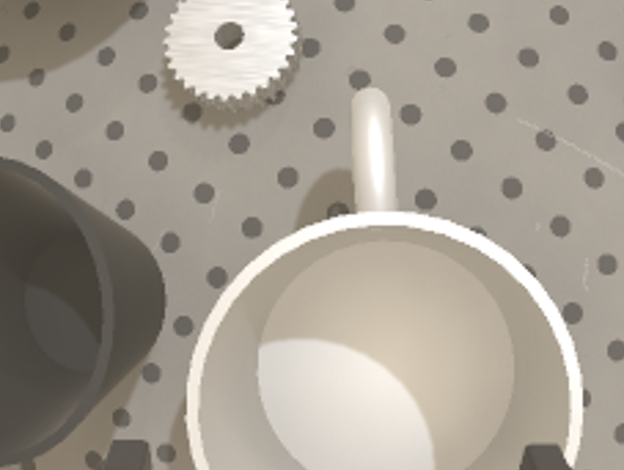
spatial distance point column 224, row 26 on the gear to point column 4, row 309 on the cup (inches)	4.9
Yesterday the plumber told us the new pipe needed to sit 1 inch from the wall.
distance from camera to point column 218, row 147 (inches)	9.2
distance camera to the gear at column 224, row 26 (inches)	8.7
